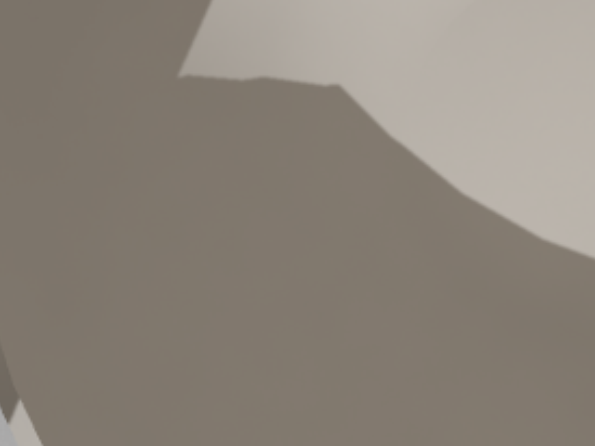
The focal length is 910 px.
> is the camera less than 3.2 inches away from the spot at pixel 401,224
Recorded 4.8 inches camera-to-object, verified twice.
No.
